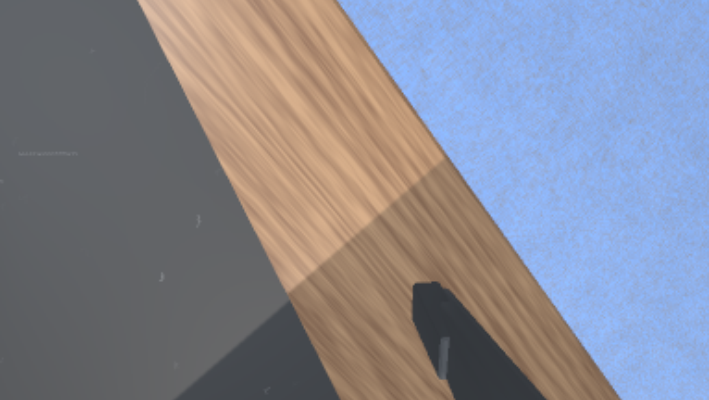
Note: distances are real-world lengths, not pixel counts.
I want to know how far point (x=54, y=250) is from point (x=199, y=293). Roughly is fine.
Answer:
6 cm
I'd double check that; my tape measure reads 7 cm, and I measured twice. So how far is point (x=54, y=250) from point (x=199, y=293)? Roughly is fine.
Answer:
7 cm
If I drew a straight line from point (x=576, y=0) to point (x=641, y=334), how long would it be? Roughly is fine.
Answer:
75 cm
